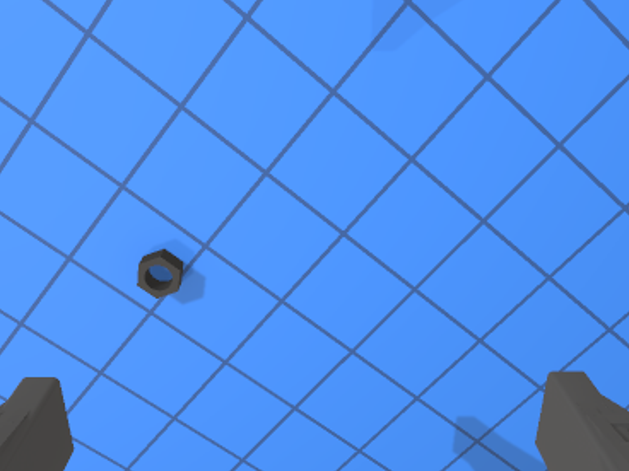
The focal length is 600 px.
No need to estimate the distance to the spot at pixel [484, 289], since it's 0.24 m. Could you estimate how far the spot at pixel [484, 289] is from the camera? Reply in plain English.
According to the information above, 0.24 m.
